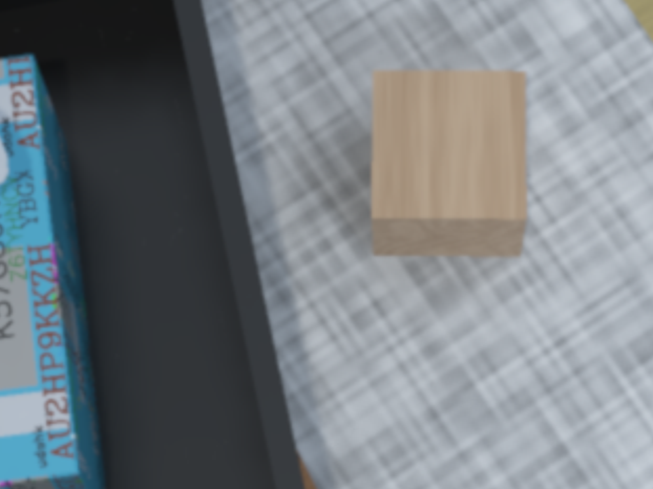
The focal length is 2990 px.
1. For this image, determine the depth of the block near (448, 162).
0.933m
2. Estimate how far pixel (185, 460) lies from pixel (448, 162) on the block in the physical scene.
0.128m
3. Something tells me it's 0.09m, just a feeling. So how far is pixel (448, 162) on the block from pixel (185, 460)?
0.128m
